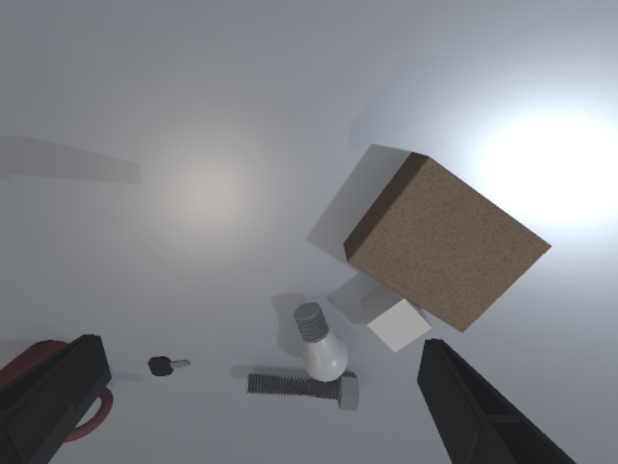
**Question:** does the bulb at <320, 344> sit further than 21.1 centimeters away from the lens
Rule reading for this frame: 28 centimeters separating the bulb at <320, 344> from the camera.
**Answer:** Yes

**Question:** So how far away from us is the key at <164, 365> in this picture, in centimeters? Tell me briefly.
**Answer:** That's 33.7 centimeters.

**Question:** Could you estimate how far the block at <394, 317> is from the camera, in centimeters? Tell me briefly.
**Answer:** 26.4 centimeters.

